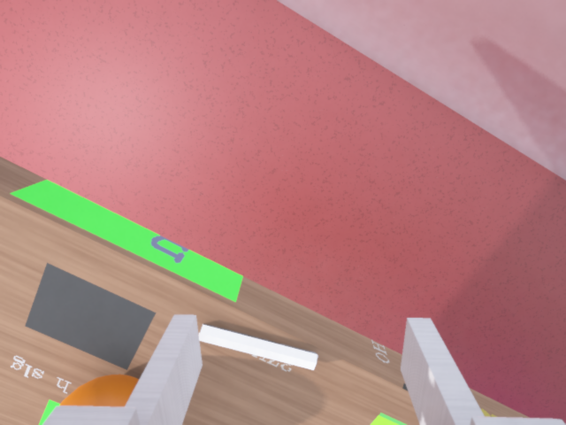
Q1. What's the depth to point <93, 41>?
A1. ~83.8 cm

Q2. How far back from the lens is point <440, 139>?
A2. ~88.8 cm

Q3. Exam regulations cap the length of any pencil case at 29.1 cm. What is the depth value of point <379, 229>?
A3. ~97.7 cm

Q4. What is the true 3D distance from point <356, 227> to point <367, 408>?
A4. ~79.9 cm

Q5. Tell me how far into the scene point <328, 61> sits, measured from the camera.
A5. ~83.5 cm

